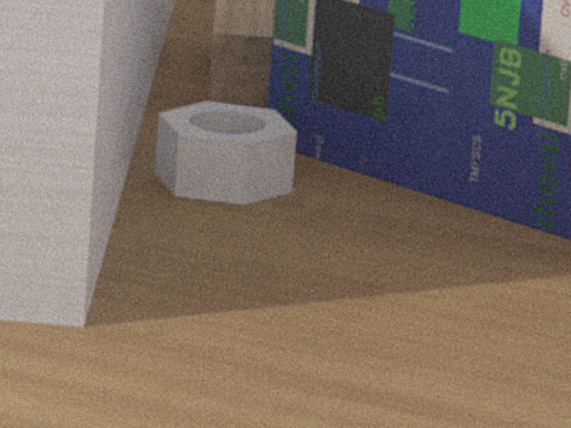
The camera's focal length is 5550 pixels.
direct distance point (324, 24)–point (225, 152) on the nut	4.4 cm.
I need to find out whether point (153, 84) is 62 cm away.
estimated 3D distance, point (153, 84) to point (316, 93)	6.1 cm.
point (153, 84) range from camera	123.1 cm.
